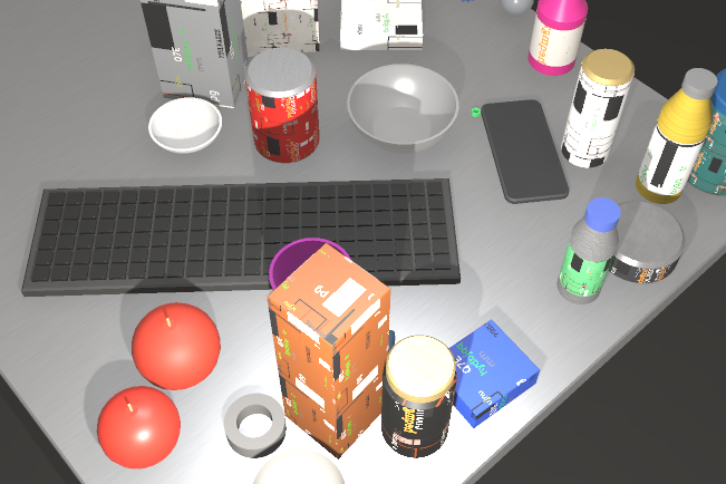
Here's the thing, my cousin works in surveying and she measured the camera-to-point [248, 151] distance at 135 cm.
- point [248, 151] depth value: 135 cm.
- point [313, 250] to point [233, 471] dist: 27 cm.
